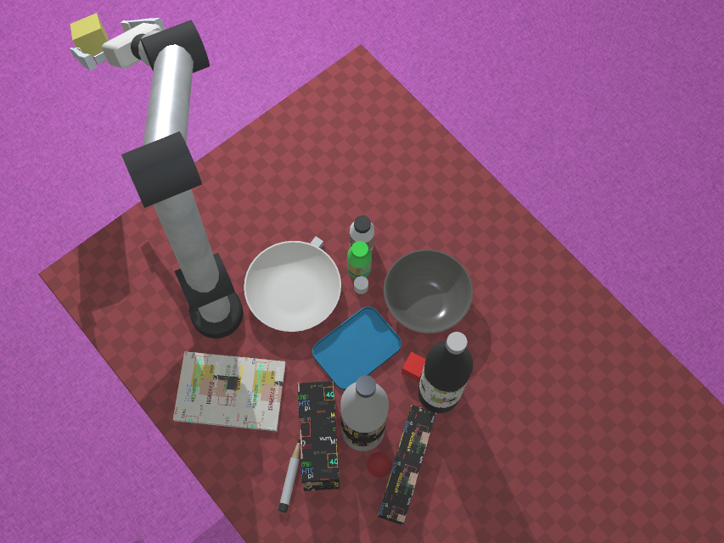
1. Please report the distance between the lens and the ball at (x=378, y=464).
I'd estimate 1.63 m.
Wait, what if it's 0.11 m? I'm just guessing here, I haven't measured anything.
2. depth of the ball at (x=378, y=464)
About 1.63 m.
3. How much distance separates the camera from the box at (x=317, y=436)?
Somewhere near 1.59 m.
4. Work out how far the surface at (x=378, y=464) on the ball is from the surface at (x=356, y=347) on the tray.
~0.22 m
